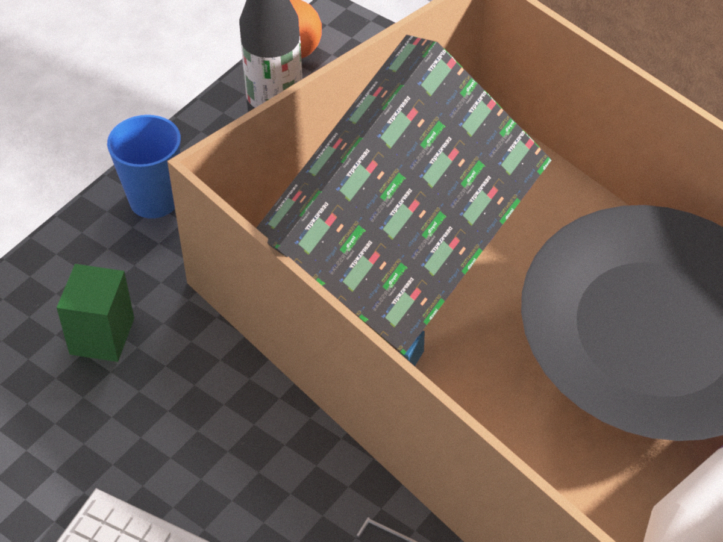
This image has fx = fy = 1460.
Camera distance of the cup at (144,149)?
1.47 meters
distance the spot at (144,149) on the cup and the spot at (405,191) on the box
0.34 meters
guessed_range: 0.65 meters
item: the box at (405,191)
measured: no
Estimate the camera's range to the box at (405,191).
1.26 meters
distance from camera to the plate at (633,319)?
1.29 meters
